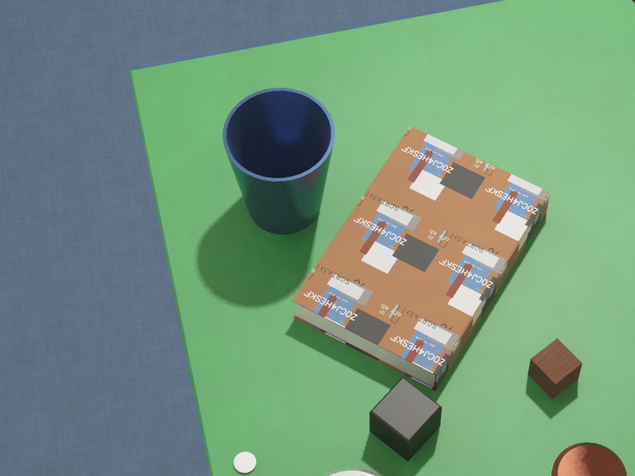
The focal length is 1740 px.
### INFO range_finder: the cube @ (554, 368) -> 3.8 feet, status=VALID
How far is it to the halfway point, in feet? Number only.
1.9

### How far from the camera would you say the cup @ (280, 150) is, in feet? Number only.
4.1

